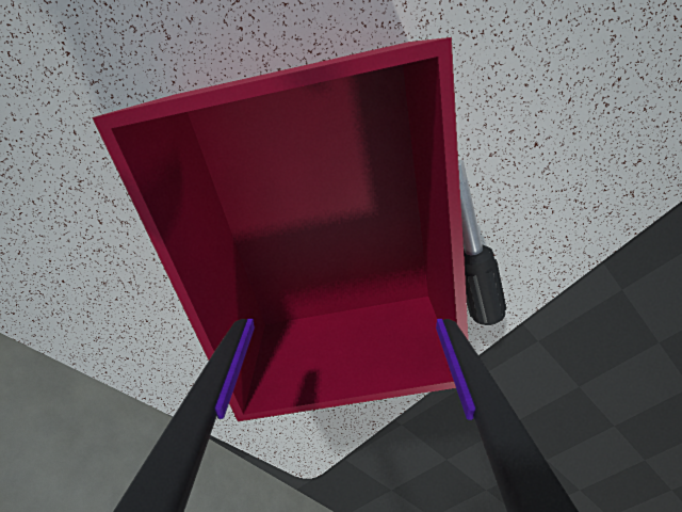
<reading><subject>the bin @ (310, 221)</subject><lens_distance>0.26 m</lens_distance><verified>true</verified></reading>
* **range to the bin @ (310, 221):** 0.26 m
